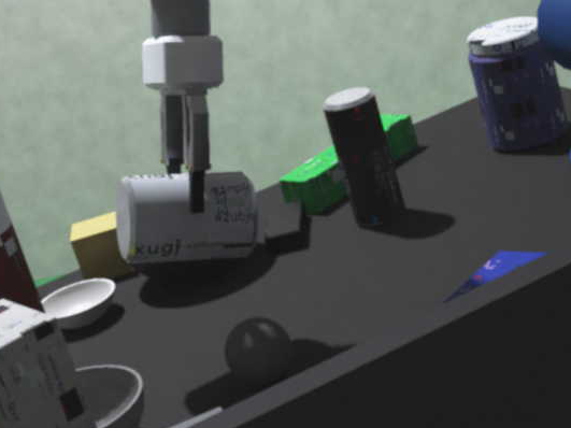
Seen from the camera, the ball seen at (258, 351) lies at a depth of 1.24 m.
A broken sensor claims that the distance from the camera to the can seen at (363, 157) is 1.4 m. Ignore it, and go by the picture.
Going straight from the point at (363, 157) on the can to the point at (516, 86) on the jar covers 0.2 m.
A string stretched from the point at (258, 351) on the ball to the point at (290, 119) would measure 2.66 m.
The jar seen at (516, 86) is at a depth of 1.57 m.
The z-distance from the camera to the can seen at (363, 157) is 1.5 m.
